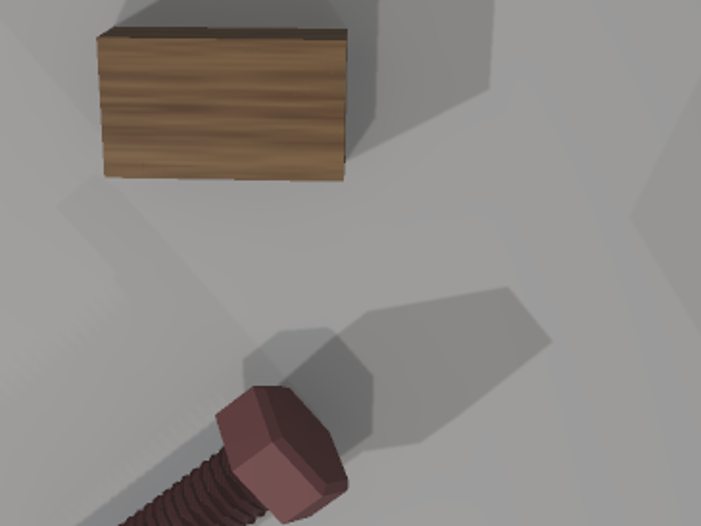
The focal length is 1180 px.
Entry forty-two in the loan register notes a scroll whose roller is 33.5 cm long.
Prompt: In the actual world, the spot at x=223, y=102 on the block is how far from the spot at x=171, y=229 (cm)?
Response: 4.2 cm

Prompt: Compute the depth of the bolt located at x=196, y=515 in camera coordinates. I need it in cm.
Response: 28.2 cm

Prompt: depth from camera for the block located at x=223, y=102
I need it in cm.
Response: 25.7 cm

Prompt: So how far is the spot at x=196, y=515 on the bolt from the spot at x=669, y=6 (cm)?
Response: 16 cm

